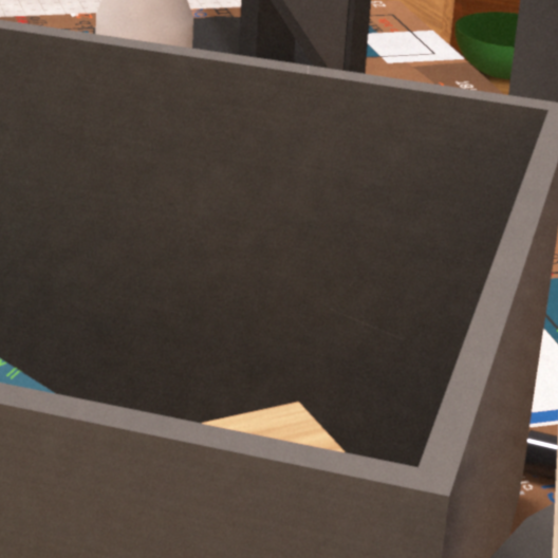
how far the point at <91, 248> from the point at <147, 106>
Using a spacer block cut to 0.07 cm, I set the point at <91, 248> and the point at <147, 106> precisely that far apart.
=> Roughly 0.07 metres. The 0.07 cm figure must have the wrong number or unit.
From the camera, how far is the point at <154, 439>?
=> About 0.391 metres.
